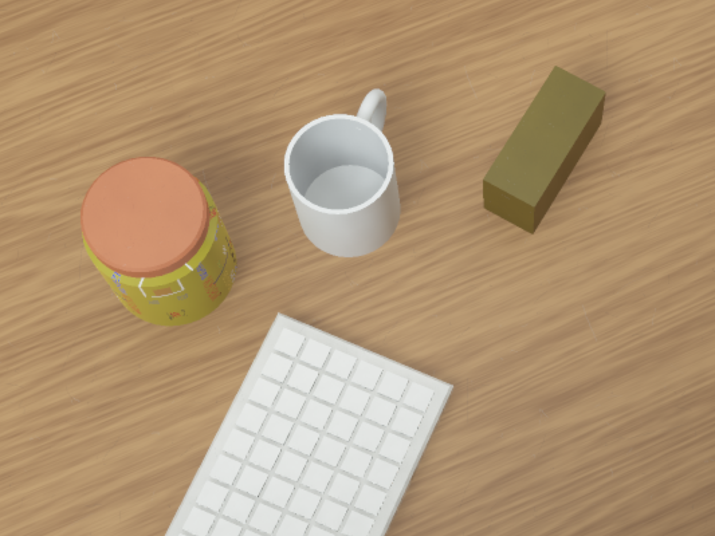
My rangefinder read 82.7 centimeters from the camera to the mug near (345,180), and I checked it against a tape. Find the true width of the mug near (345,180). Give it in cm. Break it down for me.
Depth ~ 82.7 cm (given)
Opposite edges: (289, 183), (394, 169)
Span in pixels = sqrt((394 - 289)**2 + (183 - 169)**2) = 106 px
Focal length ~ 1570 px
True span = depth * span in pixels / focal length = 82.7 * 106 / 1570 = 5.6 cm
